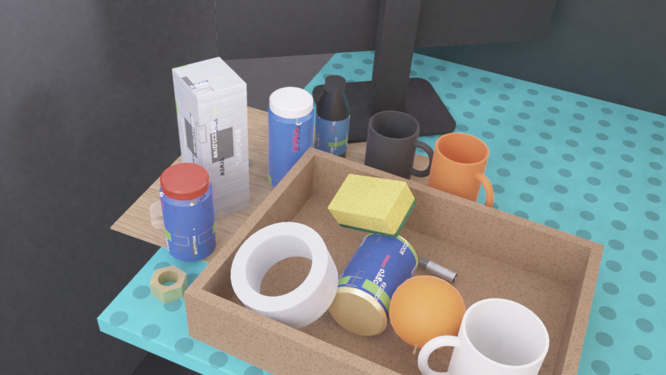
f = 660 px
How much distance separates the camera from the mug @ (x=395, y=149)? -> 93.1 centimetres, roughly.
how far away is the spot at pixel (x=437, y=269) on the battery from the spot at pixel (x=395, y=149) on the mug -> My estimate is 19 centimetres.
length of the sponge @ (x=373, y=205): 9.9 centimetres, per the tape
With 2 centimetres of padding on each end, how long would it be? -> Going by the figure you gave, it's 13.9 centimetres.
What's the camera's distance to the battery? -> The depth is 86.6 centimetres.
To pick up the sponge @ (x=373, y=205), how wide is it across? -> 6.9 centimetres wide.
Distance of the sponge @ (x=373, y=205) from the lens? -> Depth: 80.4 centimetres.
